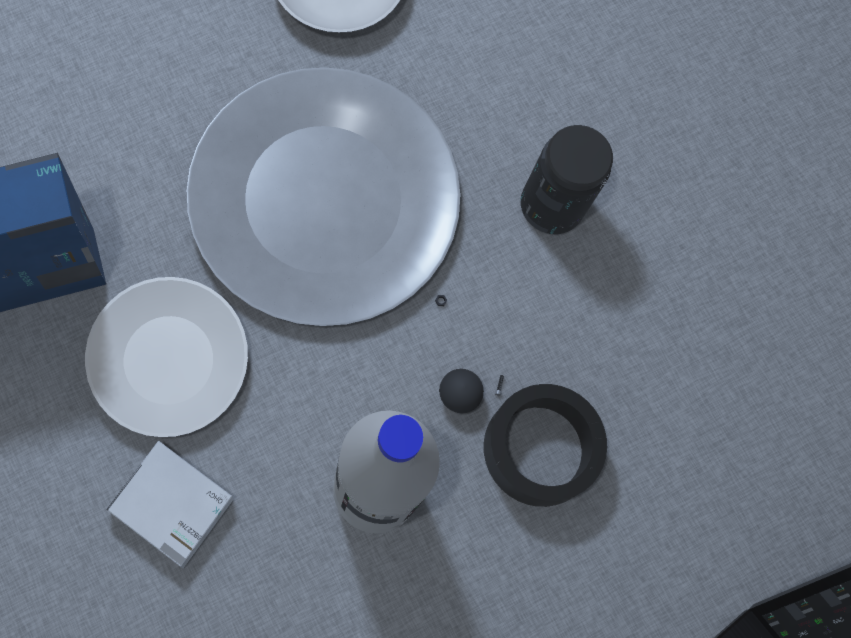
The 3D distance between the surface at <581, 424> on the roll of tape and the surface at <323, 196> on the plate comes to 31.9 centimeters.
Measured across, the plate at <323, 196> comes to 25.8 centimeters.
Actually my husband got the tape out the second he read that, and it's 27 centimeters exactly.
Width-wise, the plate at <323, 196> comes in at 27 centimeters.
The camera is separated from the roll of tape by 123 centimeters.
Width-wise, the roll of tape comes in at 11.3 centimeters.
